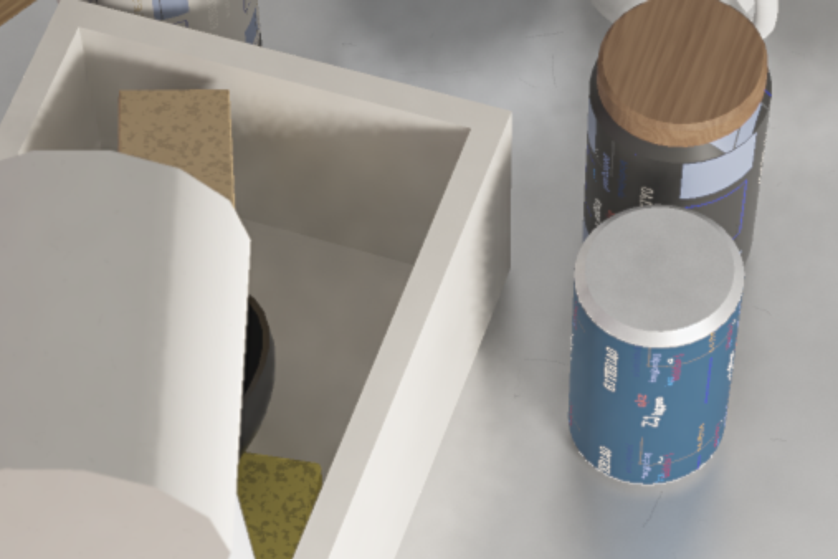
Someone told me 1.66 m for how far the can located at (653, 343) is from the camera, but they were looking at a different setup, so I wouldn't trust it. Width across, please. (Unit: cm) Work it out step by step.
Depth ≈ 127.4 cm
Endpoints: (572, 341), (734, 349)
Span in the image = √((734 - 572)² + (349 - 341)²) = 162 px
Focal length ≈ 3190 px
True span = depth × span in the image / focal length = 127.4 × 162 / 3190 = 6.5 cm
